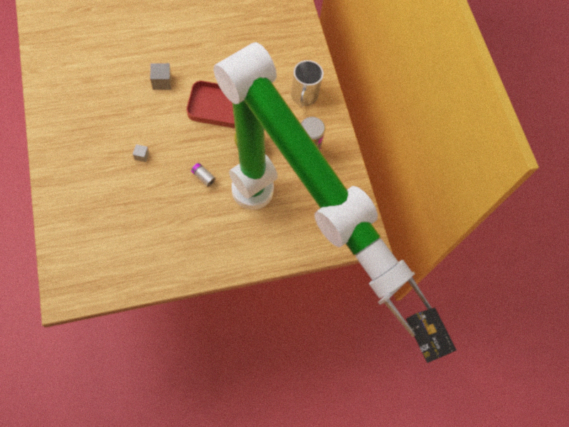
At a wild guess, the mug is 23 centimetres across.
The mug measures 7 centimetres across.
